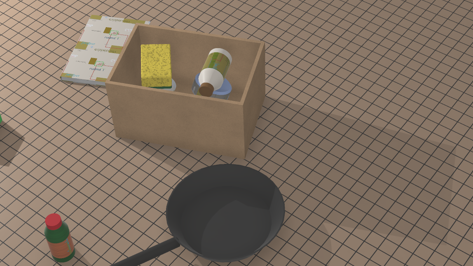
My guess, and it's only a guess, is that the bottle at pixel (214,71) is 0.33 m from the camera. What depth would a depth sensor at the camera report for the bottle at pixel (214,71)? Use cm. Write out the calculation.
Real span: about 5.1 cm
Endpoints: (203, 68), (224, 77)
Span in pixels = sqrt((224 - 203)^2 + (77 - 68)^2) = 23 px
Focal length: about 830 px
Depth = focal length * real span / span in pixels = 830 * 5.1 / 23 = 184.0 cm
